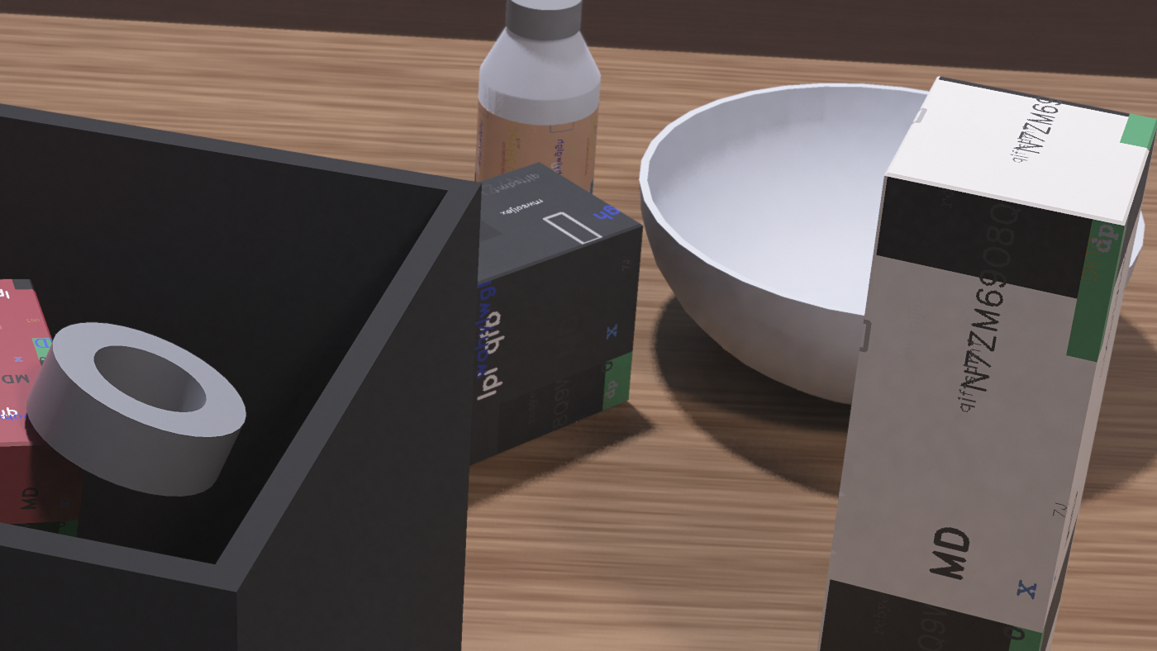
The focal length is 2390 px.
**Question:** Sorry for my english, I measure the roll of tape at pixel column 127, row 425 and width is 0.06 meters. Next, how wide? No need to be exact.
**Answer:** 0.06 meters

